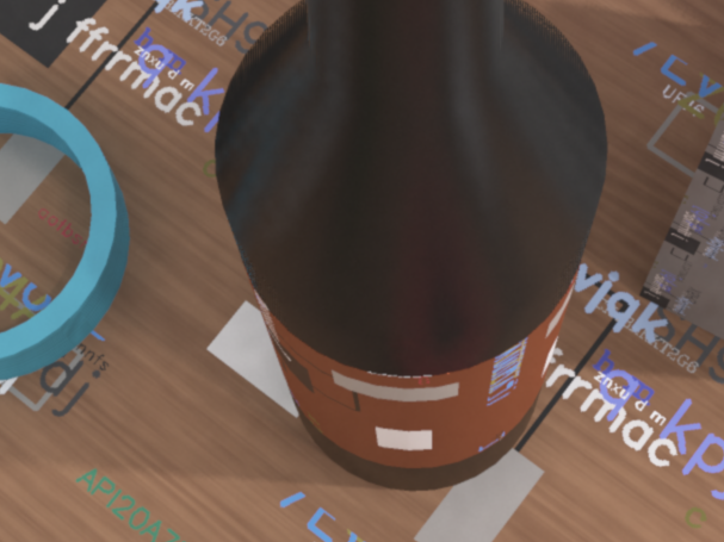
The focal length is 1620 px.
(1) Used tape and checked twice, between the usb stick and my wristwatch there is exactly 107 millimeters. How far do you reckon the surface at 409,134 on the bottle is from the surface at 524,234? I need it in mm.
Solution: 39 millimeters
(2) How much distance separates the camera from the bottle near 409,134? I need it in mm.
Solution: 266 millimeters
